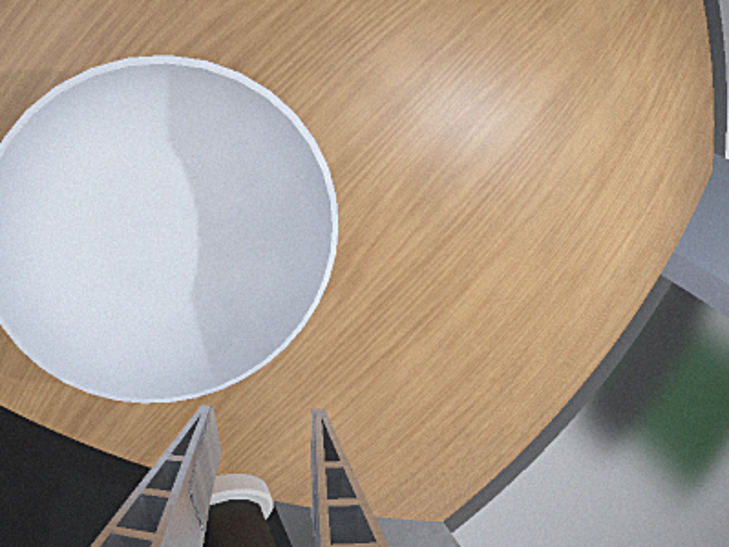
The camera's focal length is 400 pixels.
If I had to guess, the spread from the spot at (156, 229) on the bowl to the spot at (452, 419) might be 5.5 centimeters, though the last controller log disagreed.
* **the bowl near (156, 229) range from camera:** 17.7 centimeters
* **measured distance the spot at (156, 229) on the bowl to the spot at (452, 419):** 37.6 centimeters
